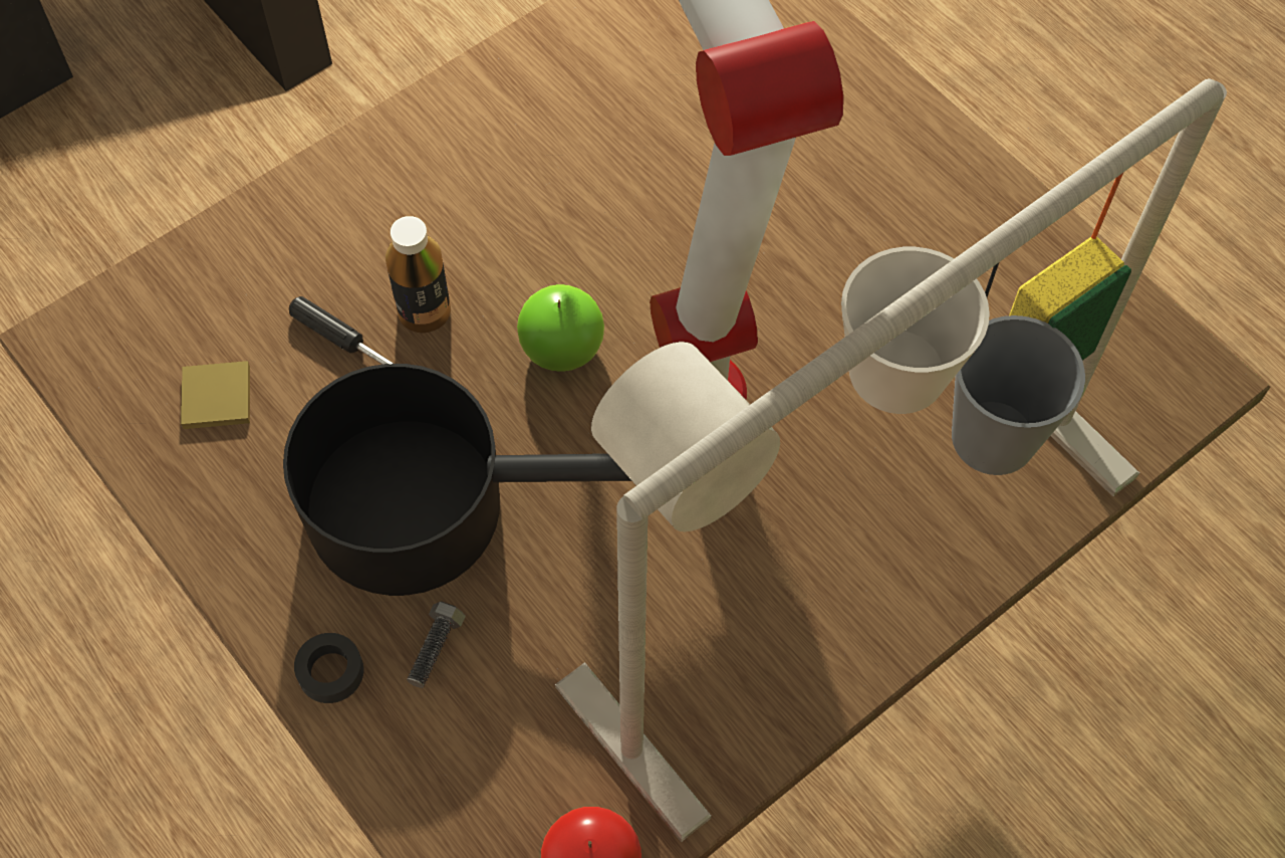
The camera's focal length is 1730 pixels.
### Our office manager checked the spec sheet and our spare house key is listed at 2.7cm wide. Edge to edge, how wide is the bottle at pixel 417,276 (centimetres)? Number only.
5

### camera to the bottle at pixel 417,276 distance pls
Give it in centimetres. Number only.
147

